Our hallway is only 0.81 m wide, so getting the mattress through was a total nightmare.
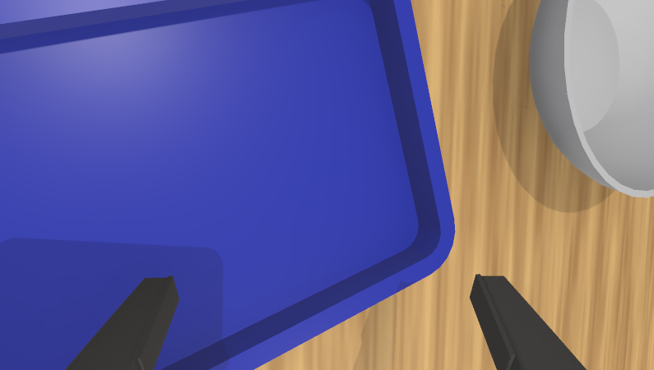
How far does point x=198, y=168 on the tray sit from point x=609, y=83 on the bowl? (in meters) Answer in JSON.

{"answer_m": 0.21}

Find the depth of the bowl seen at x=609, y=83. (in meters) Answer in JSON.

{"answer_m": 0.22}

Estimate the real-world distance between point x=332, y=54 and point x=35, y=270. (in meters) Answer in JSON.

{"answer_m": 0.11}

